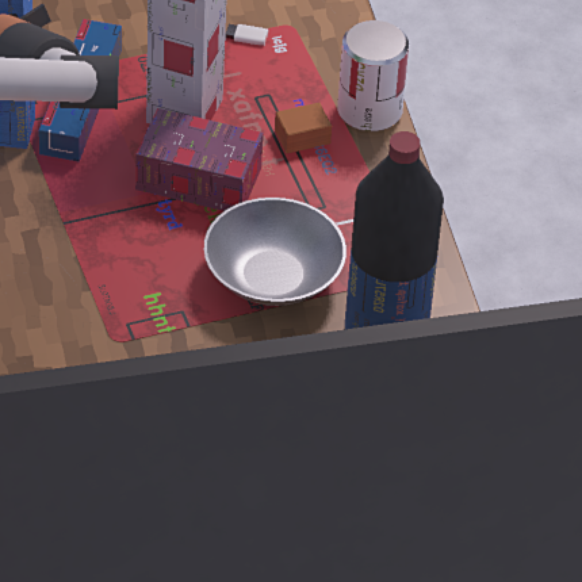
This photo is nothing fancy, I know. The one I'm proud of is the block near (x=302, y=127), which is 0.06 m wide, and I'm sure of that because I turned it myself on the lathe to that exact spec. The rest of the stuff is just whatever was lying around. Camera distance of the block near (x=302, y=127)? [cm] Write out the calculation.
Real size: about 6.0 cm (your figure)
Edge pixels: (277, 133), (330, 121)
Apparent size = sqrt((330 - 277)^2 + (133 - 121)^2) = 54 px
Focal length: about 2980 px
Distance = focal length * real size / apparent size = 2980 * 6.0 / 54 = 331.1 cm
